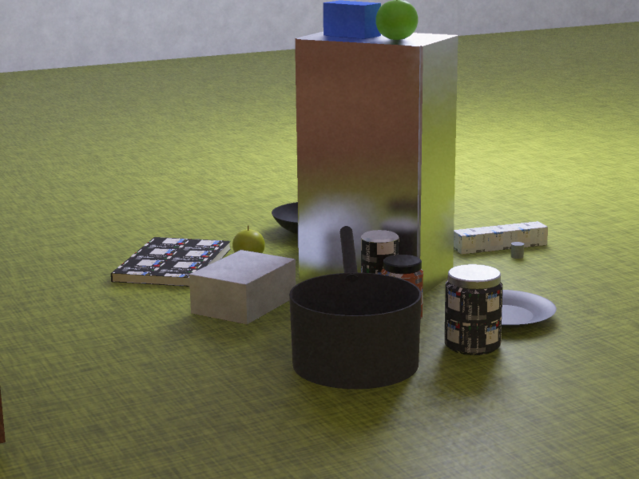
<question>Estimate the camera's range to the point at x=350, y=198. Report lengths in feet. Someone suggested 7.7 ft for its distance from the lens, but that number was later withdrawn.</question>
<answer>The camera is 7.1 ft from the point at x=350, y=198.</answer>
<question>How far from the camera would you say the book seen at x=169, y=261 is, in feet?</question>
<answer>The camera is 7.6 ft from the book seen at x=169, y=261.</answer>
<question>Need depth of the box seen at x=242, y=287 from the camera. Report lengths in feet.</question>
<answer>I'd say 6.6 ft.</answer>
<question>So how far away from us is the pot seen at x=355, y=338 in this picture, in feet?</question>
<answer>Roughly 5.7 ft from the viewpoint.</answer>
